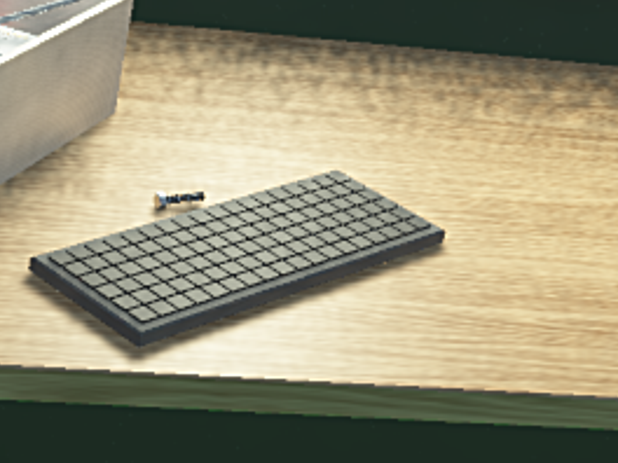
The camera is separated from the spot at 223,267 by 1.5 m.
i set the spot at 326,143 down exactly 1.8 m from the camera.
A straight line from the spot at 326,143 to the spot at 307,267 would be 0.3 m long.
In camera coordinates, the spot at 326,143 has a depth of 1.8 m.
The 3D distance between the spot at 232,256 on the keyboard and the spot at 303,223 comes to 0.1 m.
